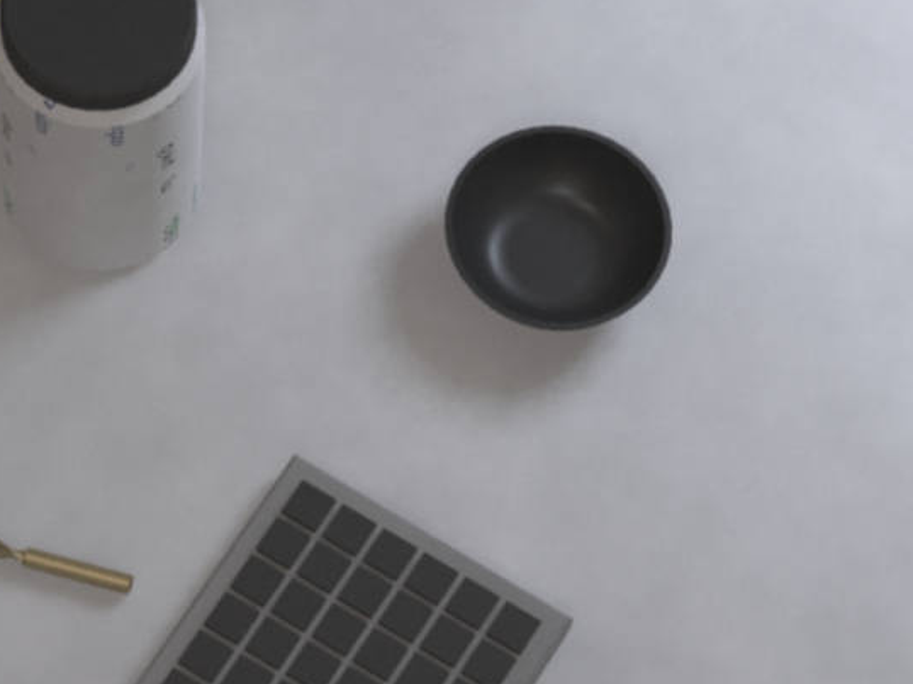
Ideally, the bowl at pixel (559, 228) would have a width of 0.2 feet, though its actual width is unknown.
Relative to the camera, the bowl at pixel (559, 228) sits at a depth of 5.6 feet.
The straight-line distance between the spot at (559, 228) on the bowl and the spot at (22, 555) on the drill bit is 0.9 feet.
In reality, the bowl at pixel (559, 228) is 0.3 feet wide.
